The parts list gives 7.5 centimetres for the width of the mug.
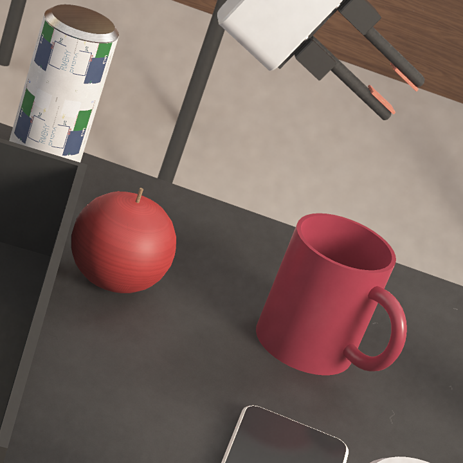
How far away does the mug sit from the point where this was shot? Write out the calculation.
True span ≈ 7.5 cm (given)
Endpoints: (276, 275), (406, 327)
Span in the image = √((406 − 276)² + (327 − 275)²) = 140 px
Focal length ≈ 1340 px
Distance from the camera = focal length × true span / span in the image = 1340 × 7.5 / 140 = 71.8 cm
